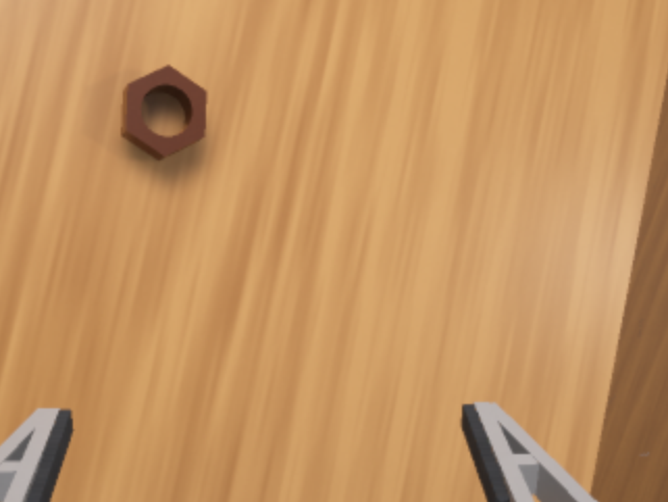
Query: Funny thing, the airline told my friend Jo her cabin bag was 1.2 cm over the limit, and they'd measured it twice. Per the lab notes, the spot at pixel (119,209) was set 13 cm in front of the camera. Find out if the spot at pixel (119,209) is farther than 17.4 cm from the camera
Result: no
